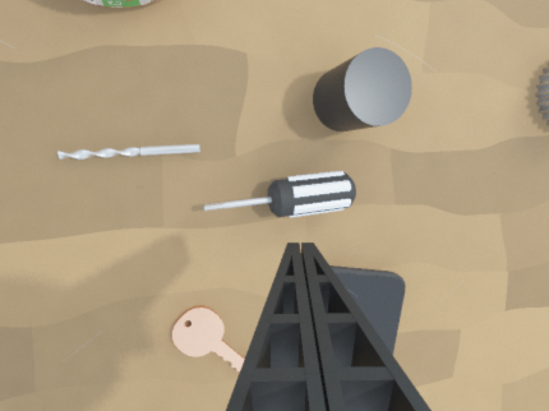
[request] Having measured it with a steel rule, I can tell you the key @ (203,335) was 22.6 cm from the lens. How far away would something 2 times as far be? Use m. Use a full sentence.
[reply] It works out to 0.452 metres.
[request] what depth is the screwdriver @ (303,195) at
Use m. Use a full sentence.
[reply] The scene depth at the screwdriver @ (303,195) is 0.209 metres.
